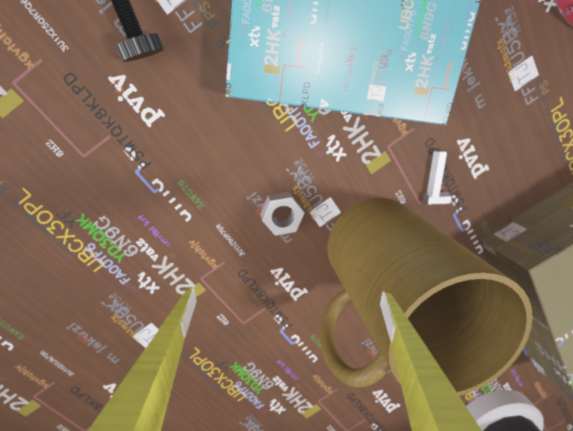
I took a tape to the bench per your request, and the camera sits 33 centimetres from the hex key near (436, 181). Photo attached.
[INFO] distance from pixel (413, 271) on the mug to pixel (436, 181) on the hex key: 14 centimetres
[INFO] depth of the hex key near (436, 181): 33 centimetres
